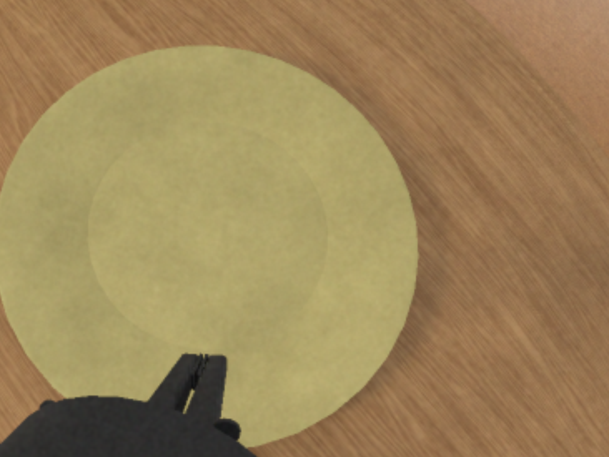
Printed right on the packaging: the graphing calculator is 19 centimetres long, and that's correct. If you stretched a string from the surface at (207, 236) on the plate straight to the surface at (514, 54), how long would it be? 41.1 centimetres.
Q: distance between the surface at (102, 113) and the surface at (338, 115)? 16.3 centimetres.
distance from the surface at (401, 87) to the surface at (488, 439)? 29.1 centimetres.
